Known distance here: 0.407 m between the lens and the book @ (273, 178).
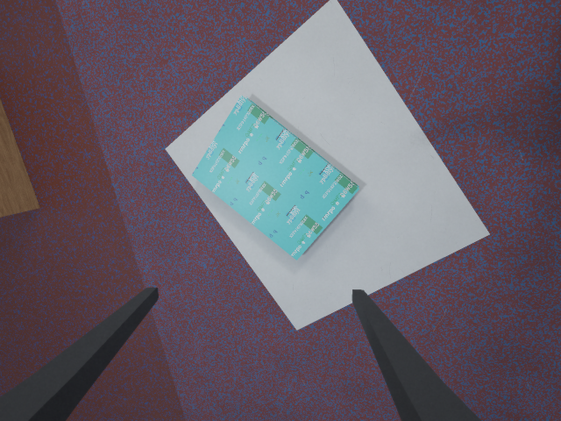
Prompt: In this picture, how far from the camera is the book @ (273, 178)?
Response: 0.407 m.

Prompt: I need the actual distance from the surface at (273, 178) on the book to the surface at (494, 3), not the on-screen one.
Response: Approximately 0.316 m.

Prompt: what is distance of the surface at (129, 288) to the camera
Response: Approximately 1.905 m.

